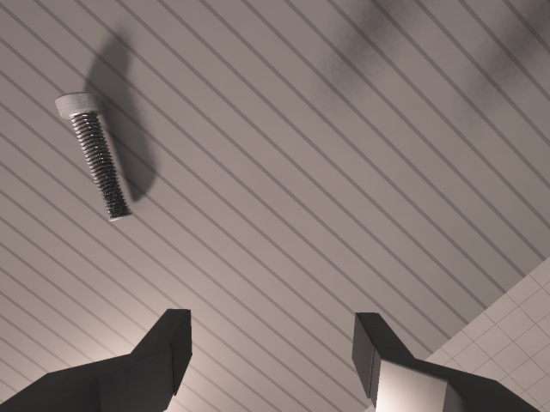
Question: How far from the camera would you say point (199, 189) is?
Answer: Approximately 15.2 cm.

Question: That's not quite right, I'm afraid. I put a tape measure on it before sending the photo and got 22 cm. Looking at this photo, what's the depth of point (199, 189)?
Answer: The depth is 22 cm.

